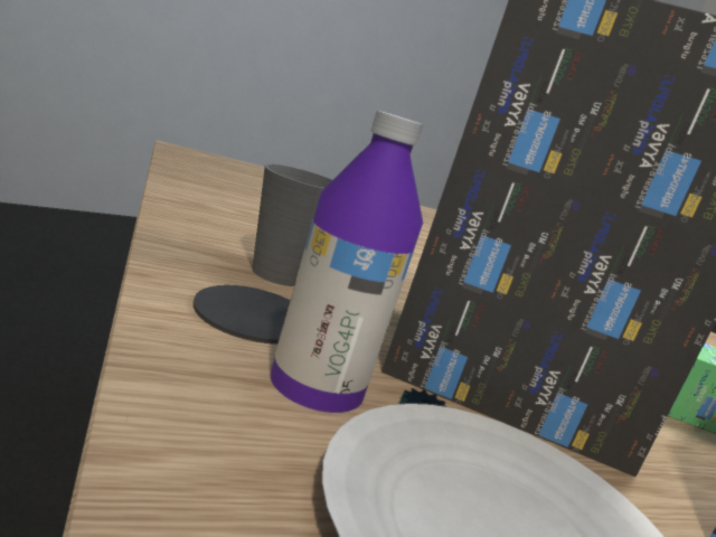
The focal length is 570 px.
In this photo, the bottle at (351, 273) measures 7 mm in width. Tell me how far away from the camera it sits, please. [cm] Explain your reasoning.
7 mm can't be right, so I'll go by the picture.
Physical size ~ 6.5 cm
Edge pixels: (305, 246), (404, 279)
Apparent size = sqrt((404 - 305)**2 + (279 - 246)**2) = 104 px
Depth = focal length * physical size / apparent size = 570 * 6.5 / 104 = 35.6 cm
